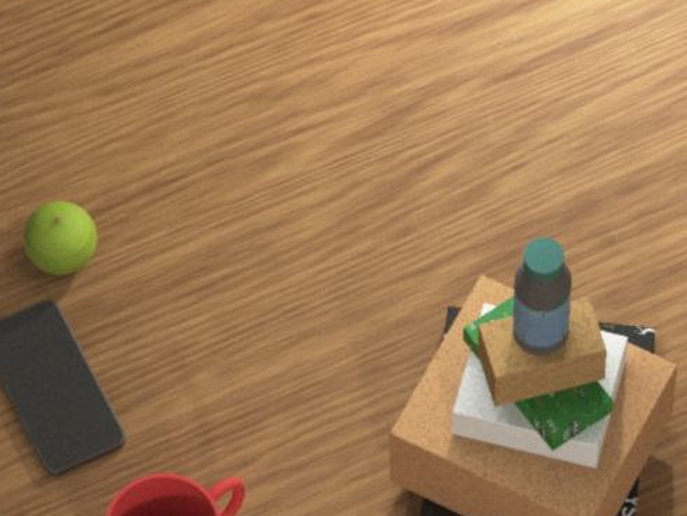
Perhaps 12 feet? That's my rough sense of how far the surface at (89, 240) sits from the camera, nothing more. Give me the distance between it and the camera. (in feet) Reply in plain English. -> Looks like 12.7 feet.
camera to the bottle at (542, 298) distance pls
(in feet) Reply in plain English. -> I'd estimate 11.6 feet.
